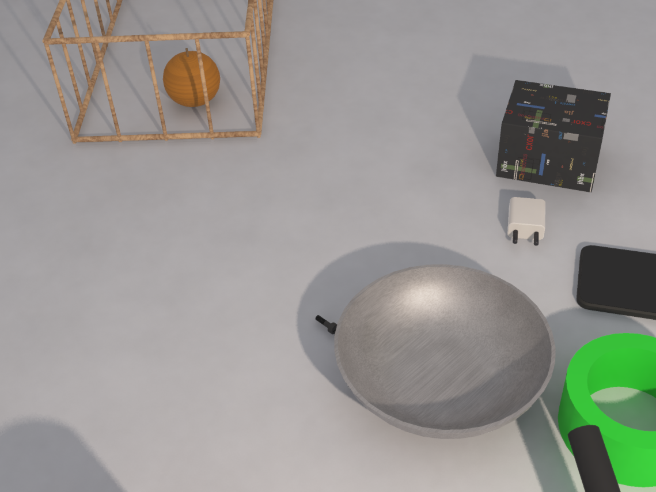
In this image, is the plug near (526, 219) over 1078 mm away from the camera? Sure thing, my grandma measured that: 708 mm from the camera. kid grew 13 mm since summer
No.

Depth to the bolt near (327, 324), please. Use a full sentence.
The camera sees the bolt near (327, 324) at a depth of 652 mm.

